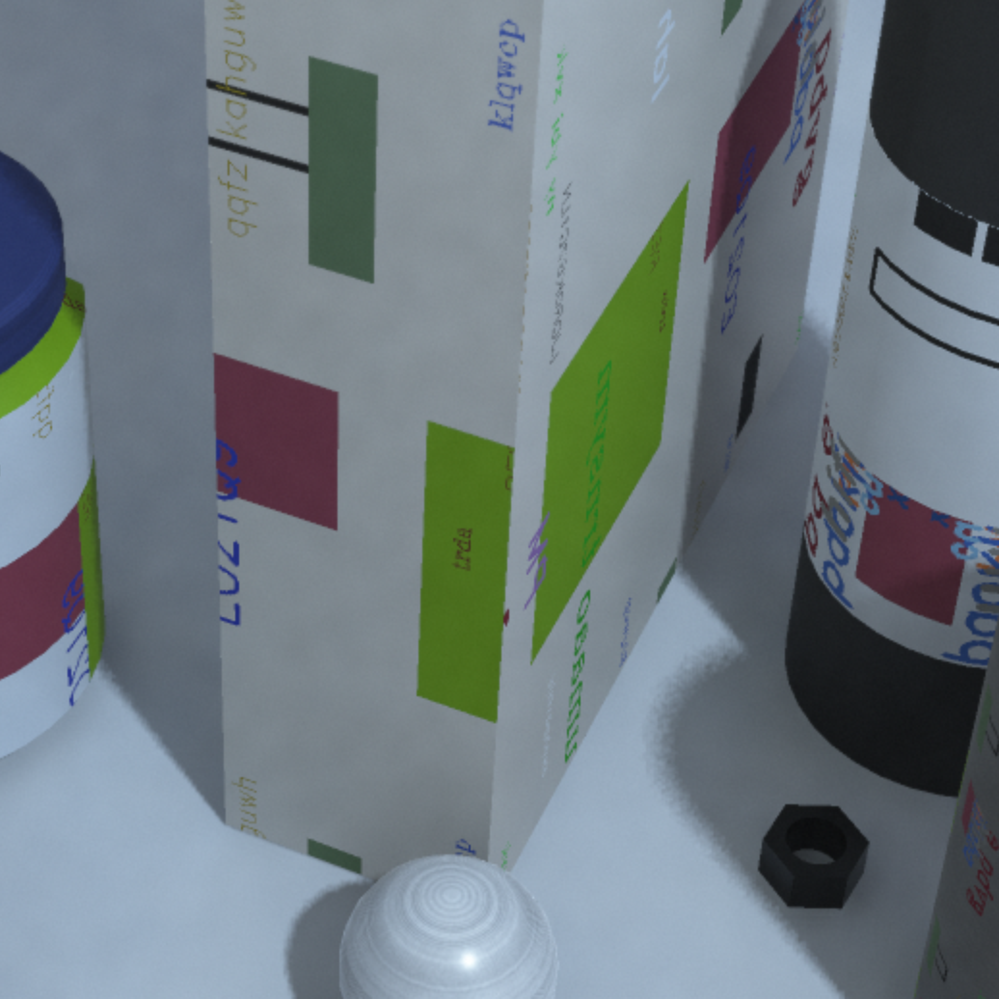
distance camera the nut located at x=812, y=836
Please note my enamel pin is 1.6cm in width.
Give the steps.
True size: about 2.2 cm
Endpoints: (759, 852), (865, 861)
Size in pixels = sqrt((865 - 759)^2 + (861 - 852)^2) = 106 px
Focal length: about 2750 px
Depth = focal length * true size / size in pixels = 2750 * 2.2 / 106 = 57.1 cm
